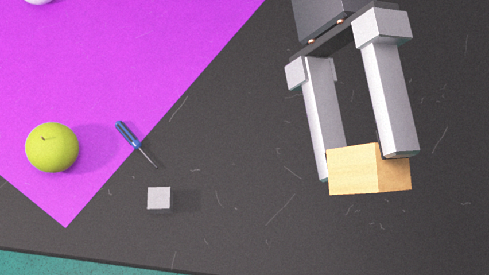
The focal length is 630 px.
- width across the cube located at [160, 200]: 3.1 cm
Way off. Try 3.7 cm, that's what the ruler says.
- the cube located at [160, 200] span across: 3.7 cm
